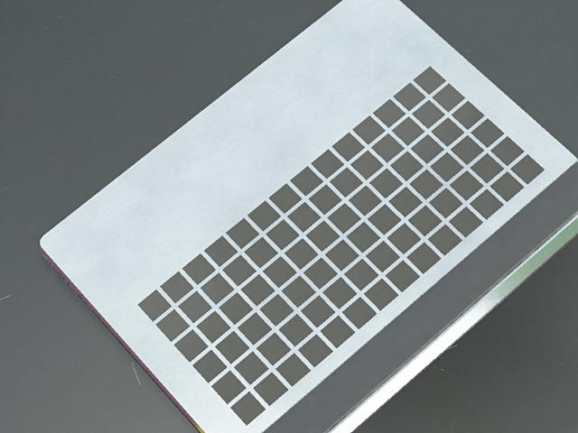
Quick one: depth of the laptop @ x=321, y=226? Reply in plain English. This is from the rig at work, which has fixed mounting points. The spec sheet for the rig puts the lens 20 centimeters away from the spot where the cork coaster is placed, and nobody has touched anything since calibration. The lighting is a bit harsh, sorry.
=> Depth: 95.4 centimeters.
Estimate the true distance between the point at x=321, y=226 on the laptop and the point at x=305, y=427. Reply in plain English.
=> My estimate is 20.4 centimeters.
